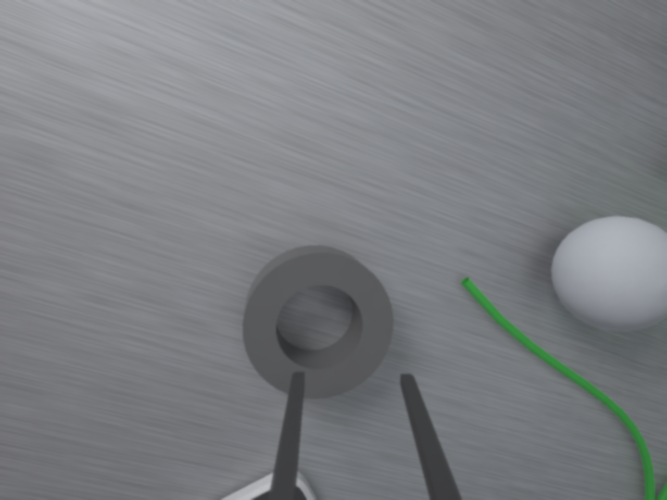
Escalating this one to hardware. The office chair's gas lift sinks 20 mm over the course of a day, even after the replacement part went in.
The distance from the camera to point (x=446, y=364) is 194 mm.
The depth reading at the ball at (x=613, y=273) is 155 mm.
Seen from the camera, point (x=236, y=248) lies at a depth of 171 mm.
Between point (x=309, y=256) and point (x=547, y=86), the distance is 121 mm.
